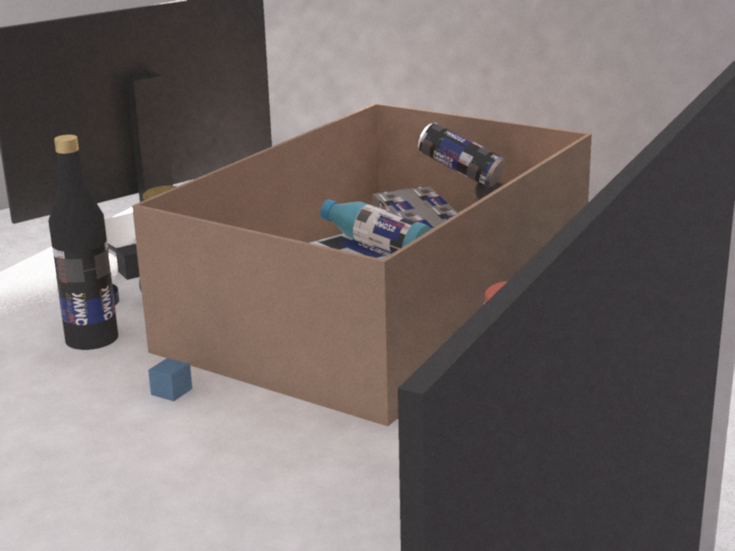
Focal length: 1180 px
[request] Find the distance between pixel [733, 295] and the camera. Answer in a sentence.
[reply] The scene depth at pixel [733, 295] is 214.4 cm.
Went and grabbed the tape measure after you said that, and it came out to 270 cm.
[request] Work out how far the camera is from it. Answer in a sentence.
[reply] Along the camera's viewing axis, pixel [733, 295] is 270 cm out.
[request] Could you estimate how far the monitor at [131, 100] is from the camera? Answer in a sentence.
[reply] The monitor at [131, 100] sits 251 cm from the camera.
